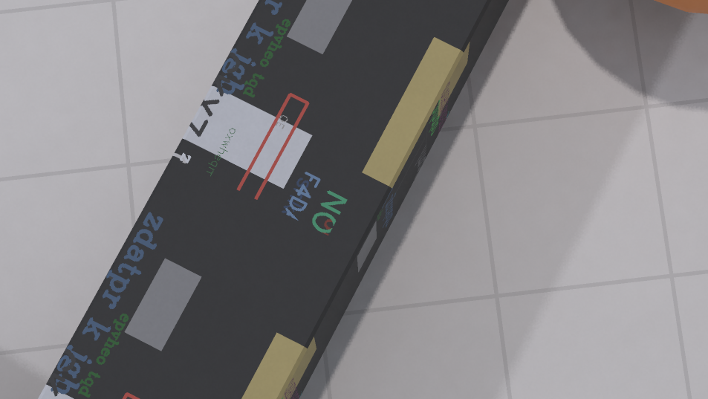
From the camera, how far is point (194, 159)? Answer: ~49.1 cm
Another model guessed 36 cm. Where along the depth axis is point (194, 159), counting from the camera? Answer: ~49.1 cm
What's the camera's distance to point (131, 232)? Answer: ~48.8 cm
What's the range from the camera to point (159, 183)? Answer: ~49 cm
